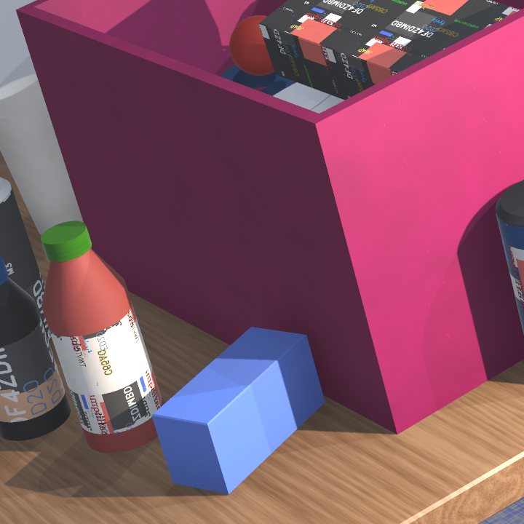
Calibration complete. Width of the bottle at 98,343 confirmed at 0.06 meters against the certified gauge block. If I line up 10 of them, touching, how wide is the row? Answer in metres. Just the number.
0.6
